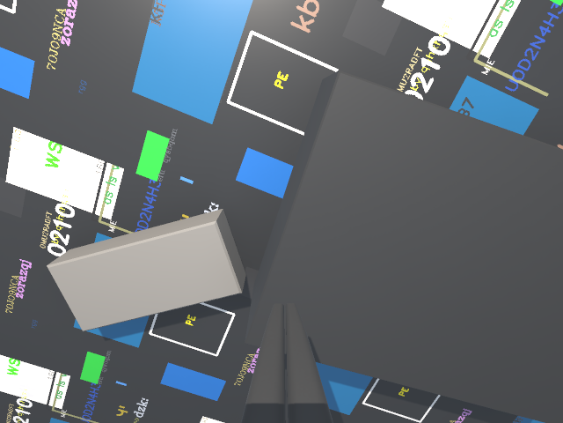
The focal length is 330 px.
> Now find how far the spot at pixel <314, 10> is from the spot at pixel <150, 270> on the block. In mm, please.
179mm or so.
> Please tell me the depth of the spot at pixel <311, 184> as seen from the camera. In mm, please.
About 151mm from the camera.
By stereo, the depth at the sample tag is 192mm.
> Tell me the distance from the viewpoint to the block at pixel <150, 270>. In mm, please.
I'd estimate 205mm.
